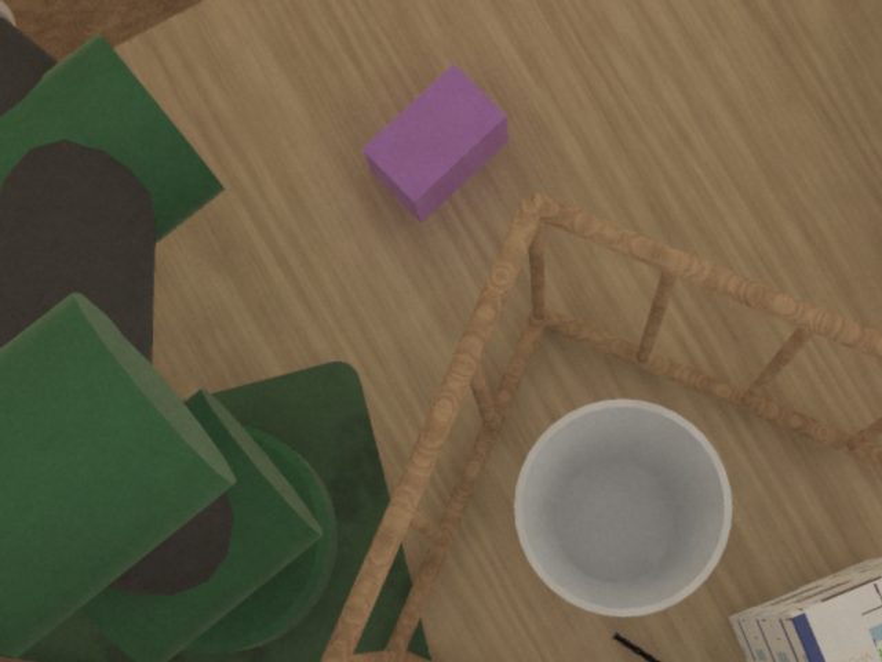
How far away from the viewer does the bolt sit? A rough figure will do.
~70 cm.
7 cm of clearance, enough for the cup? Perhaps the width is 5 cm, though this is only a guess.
No.
